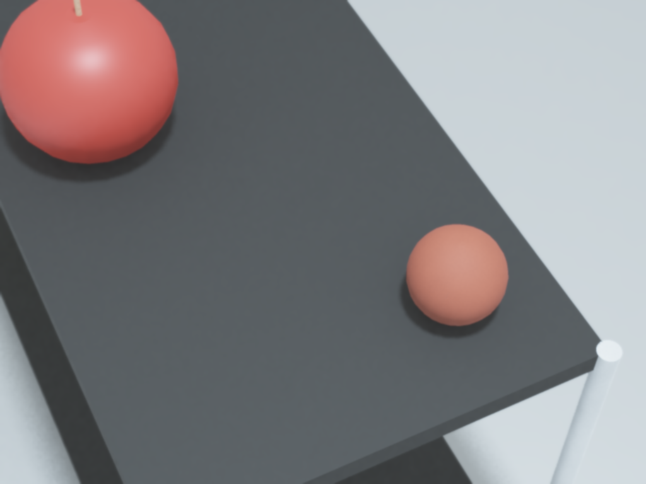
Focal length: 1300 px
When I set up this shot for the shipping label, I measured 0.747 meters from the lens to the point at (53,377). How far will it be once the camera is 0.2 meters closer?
0.547 meters
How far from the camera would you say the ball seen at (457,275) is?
Roughly 0.49 meters
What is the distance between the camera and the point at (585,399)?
Roughly 0.537 meters
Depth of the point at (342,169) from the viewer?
Roughly 0.57 meters
